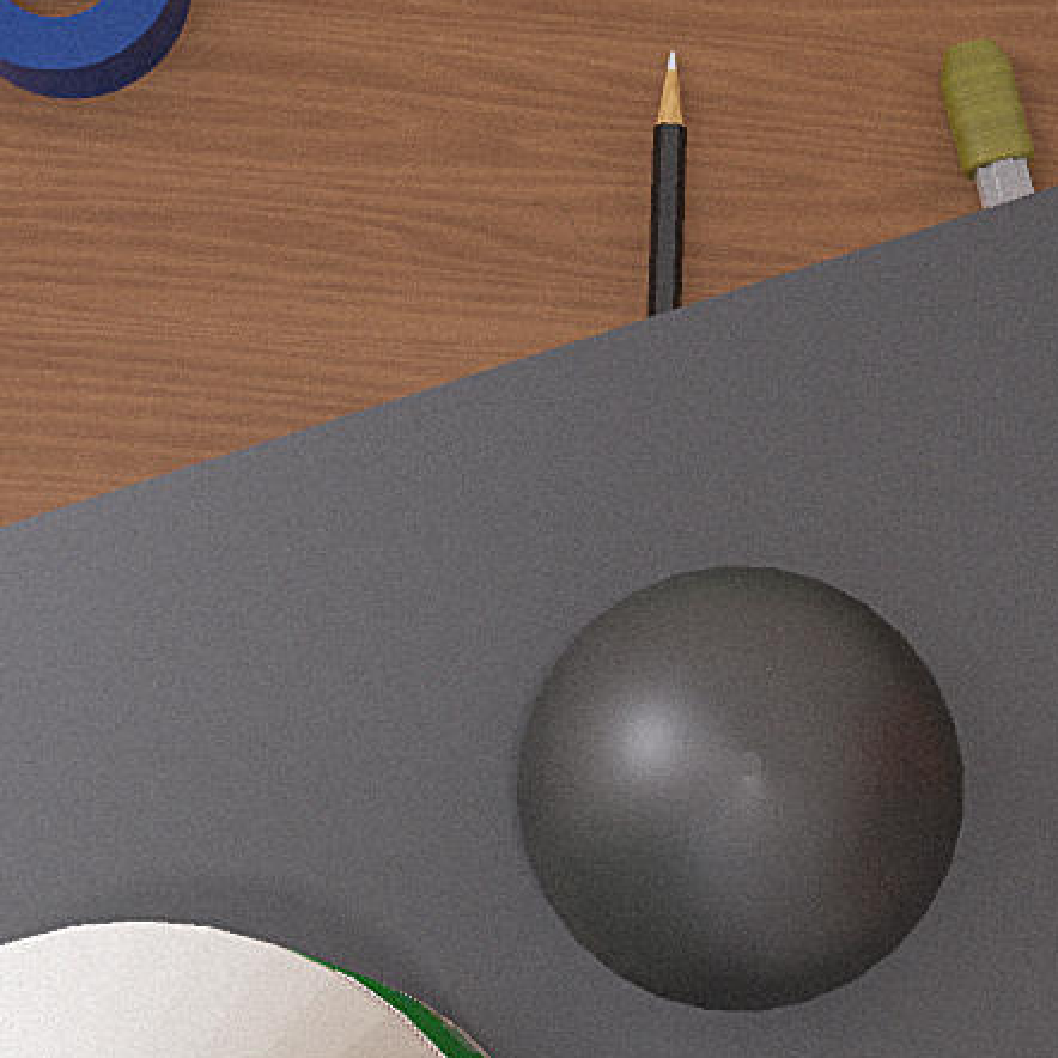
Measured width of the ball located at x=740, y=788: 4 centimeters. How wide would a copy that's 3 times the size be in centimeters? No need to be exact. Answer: 12 centimeters
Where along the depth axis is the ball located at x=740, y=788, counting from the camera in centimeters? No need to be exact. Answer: 23 centimeters
